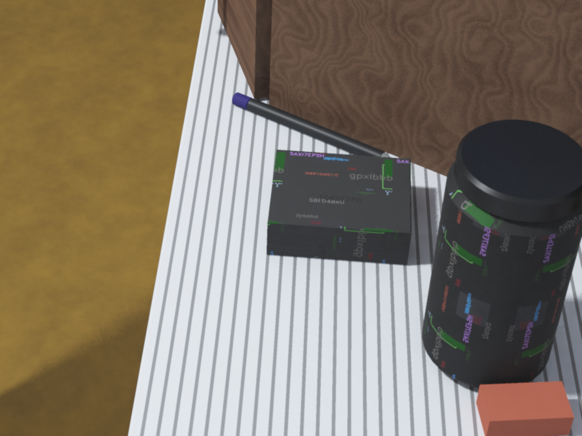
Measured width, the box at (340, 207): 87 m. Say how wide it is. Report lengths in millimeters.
Roughly 87 mm. The 87 m figure must have the wrong number or unit.
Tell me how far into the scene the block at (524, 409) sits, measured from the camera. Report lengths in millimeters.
635 mm
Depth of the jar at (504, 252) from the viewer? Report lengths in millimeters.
591 mm
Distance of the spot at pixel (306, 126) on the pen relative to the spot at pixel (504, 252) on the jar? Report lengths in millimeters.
267 mm
